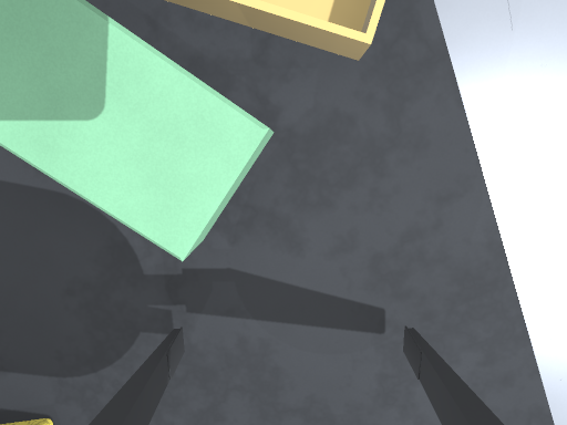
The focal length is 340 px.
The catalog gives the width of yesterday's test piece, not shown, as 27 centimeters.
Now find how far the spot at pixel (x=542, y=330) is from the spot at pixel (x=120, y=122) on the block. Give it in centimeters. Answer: 18.5
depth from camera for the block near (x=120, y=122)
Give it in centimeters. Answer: 10.4
